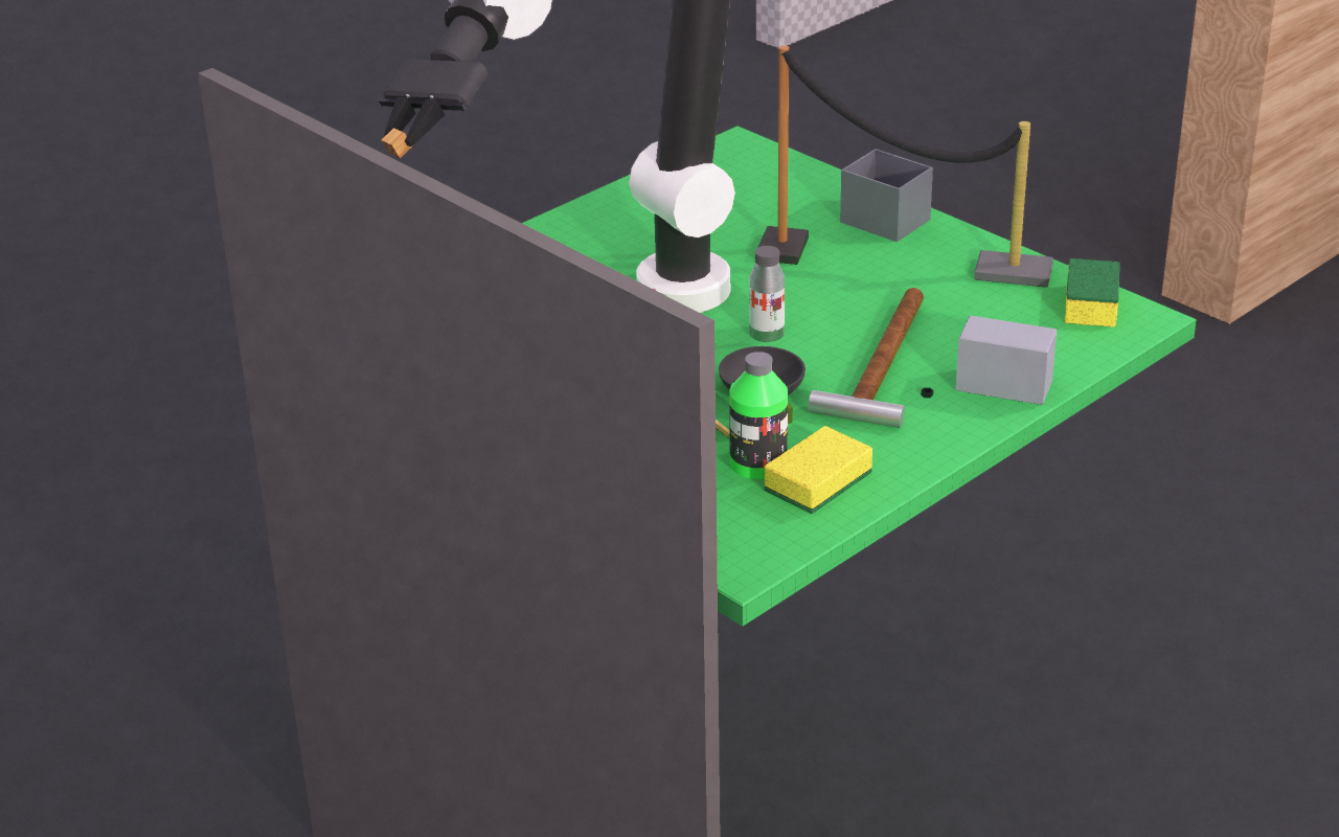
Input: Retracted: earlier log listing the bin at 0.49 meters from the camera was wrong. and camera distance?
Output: ~2.88 meters
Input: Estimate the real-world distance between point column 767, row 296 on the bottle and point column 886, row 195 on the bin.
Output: ~0.31 meters
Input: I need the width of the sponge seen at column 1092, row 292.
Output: ~0.06 meters
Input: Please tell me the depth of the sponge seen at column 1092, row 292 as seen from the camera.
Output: ~2.7 meters
